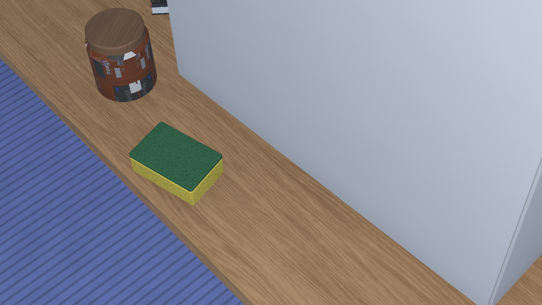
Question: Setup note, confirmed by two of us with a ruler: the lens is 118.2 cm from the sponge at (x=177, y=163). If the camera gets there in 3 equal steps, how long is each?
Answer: 39.4 cm.

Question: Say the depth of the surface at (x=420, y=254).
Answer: 111.3 cm.

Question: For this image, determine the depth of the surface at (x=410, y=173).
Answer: 101.4 cm.

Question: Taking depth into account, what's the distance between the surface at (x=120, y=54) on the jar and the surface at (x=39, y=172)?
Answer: 101.4 cm.

